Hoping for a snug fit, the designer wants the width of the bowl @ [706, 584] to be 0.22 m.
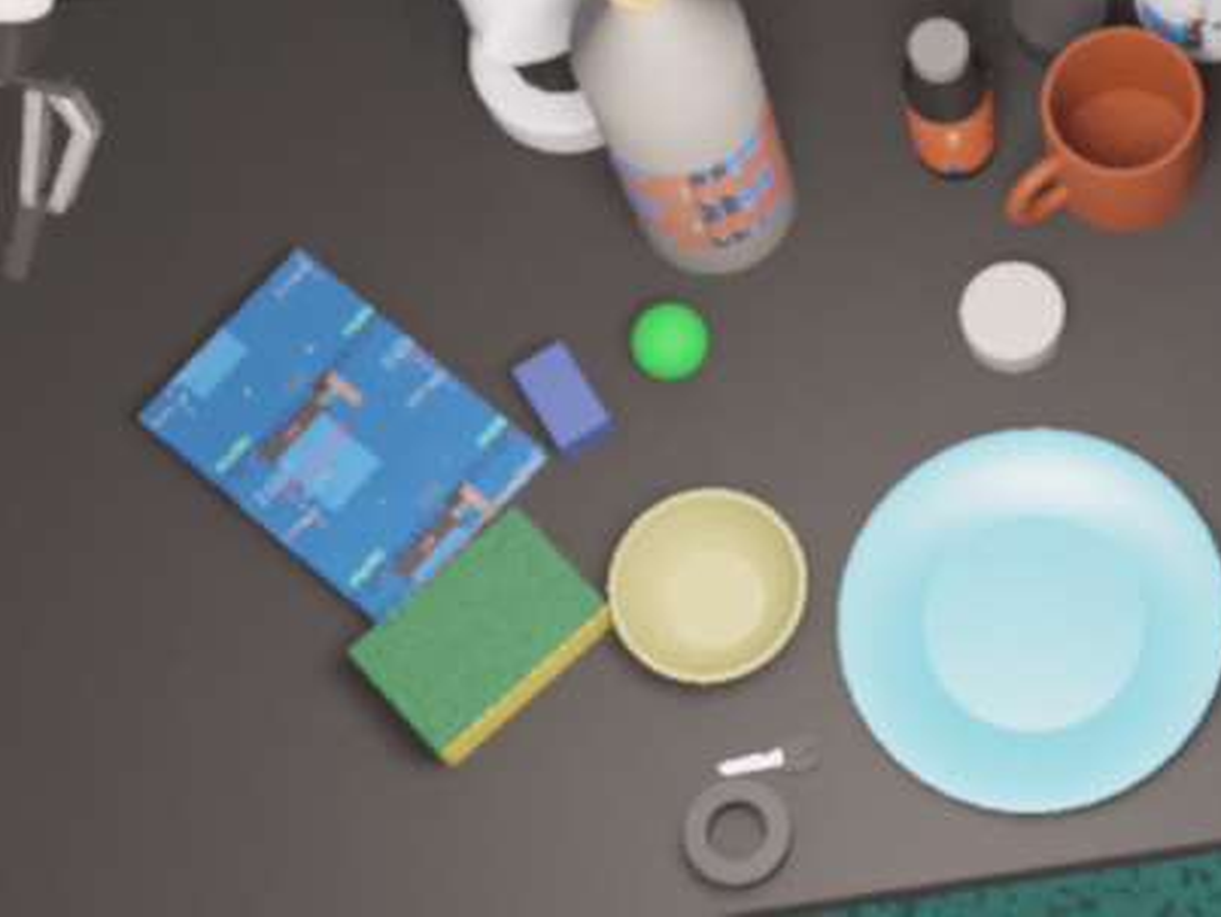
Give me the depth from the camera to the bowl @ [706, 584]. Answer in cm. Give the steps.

Actual size ≈ 10.0 cm
Edges: (612, 584), (803, 584)
Size in the image = 803 - 612 = 191 px
Focal length ≈ 3840 px
Depth = focal length × actual size / size in the image = 3840 × 10.0 / 191 = 201.0 cm
